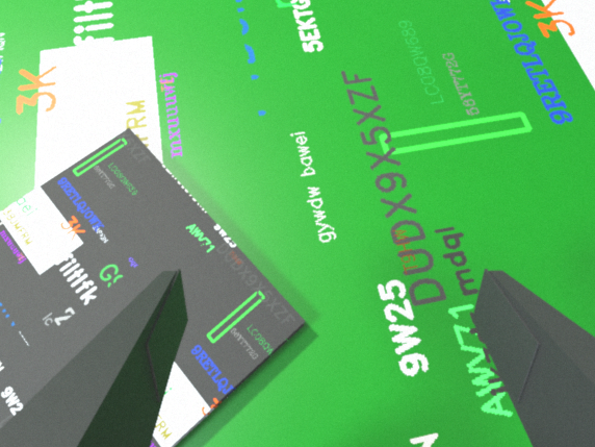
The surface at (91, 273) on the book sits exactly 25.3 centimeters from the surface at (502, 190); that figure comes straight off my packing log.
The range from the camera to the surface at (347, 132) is 28.6 centimeters.
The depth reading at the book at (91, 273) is 23.1 centimeters.
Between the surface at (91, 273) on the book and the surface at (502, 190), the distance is 25.3 centimeters.
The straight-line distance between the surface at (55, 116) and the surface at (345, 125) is 19.7 centimeters.
